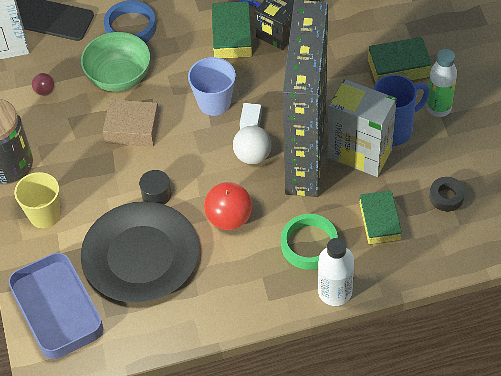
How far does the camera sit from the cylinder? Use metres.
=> Approx. 2.13 m.
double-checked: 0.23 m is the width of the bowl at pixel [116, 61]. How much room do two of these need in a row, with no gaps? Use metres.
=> 0.46 m.
